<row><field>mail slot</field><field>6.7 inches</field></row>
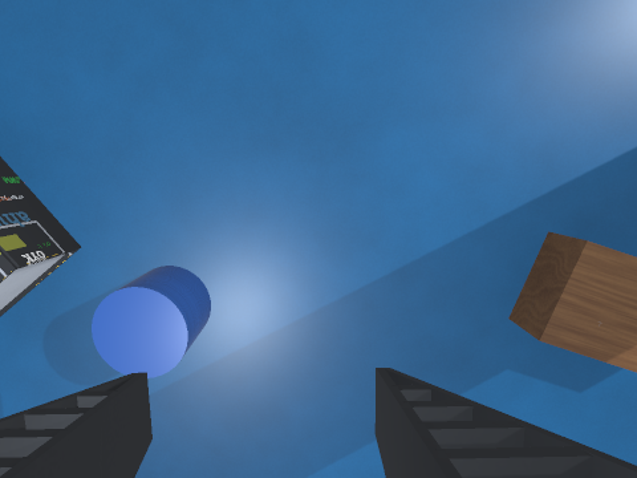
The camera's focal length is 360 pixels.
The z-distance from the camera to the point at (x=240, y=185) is 5.9 inches.
